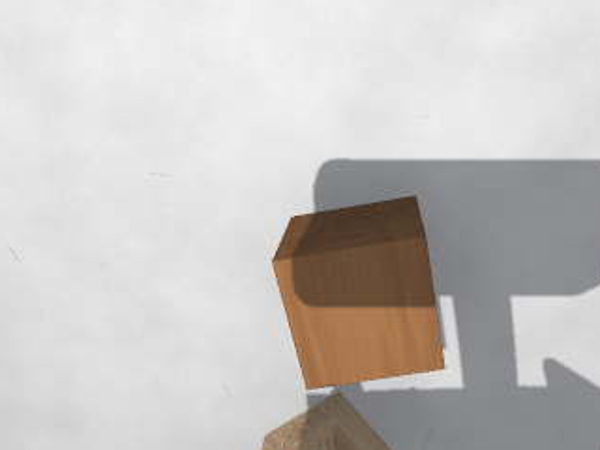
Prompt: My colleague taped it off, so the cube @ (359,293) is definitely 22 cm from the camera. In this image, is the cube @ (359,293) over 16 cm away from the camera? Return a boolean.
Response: True

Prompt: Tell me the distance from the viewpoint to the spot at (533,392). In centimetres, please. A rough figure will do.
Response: 29

